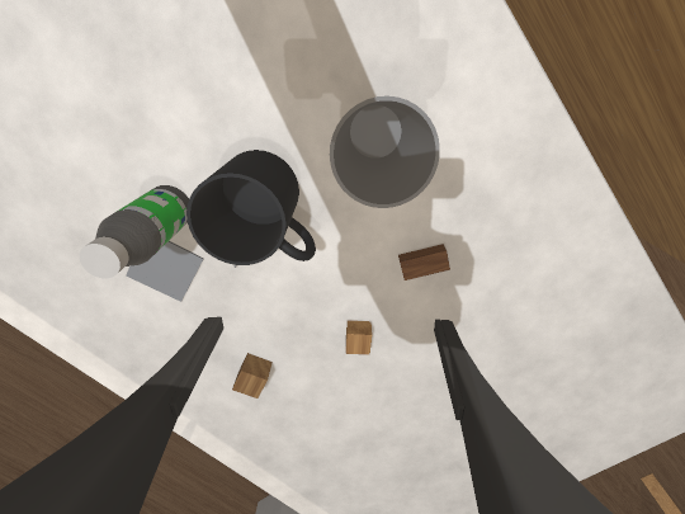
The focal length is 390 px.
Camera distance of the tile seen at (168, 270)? 18 inches.
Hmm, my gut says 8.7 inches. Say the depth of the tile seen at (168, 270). 18 inches.
